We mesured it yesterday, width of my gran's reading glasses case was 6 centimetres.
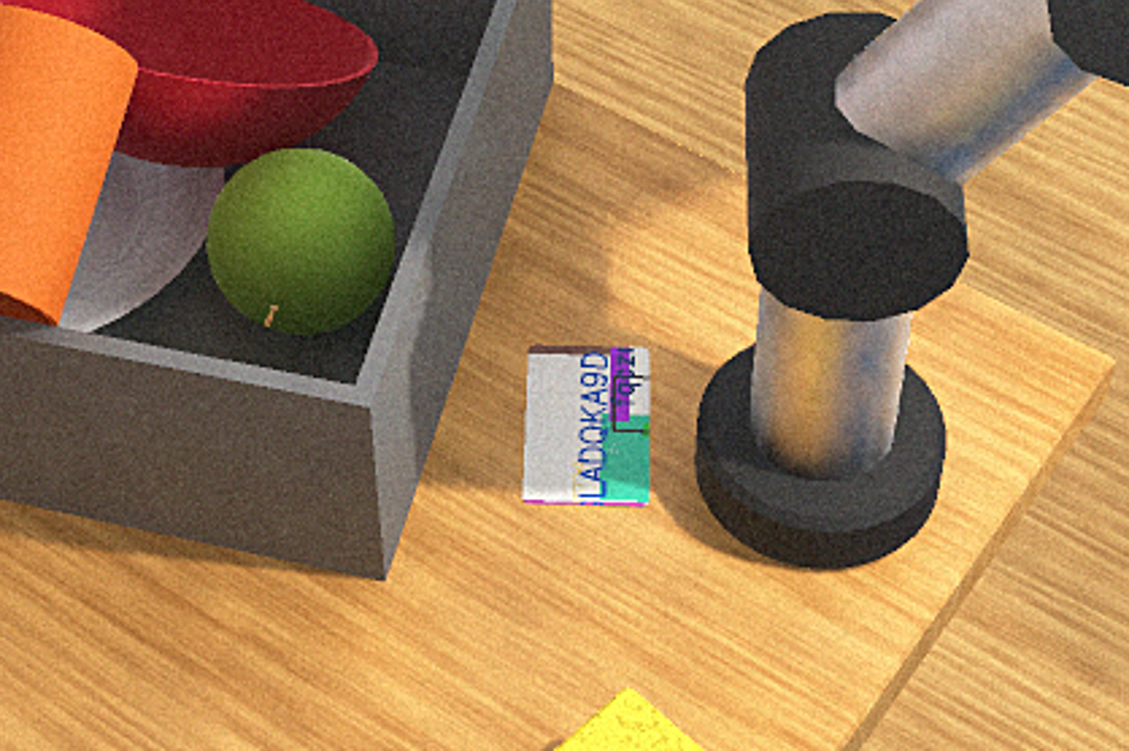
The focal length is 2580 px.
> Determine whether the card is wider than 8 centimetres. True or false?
false
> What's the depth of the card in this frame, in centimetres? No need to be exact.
around 113 centimetres
